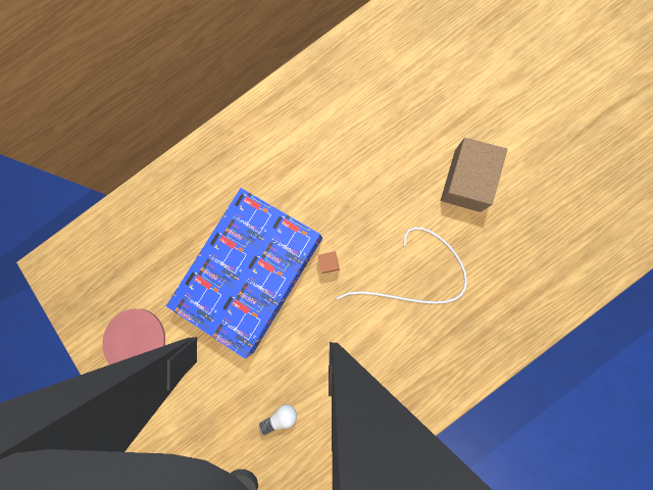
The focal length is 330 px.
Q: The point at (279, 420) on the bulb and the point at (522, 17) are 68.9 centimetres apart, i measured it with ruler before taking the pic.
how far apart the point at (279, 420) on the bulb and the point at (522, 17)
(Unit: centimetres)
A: 68.9
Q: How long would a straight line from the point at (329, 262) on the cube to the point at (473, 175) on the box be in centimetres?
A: 22.6
